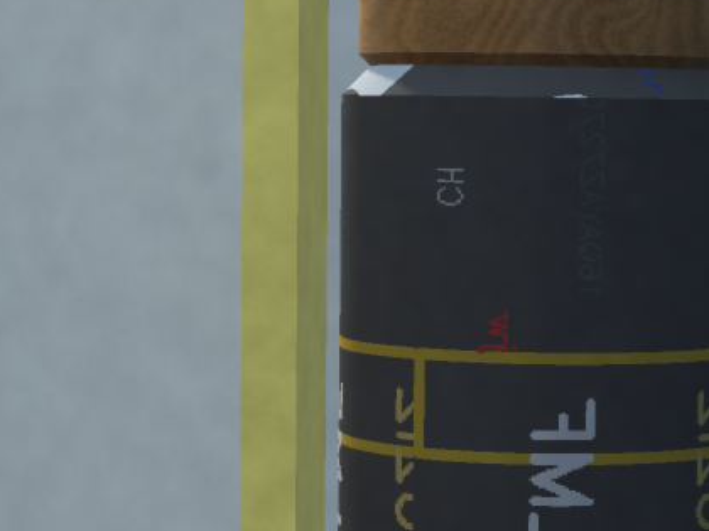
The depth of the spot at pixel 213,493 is 3985 mm.
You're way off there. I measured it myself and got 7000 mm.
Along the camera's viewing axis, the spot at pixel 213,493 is 7000 mm out.
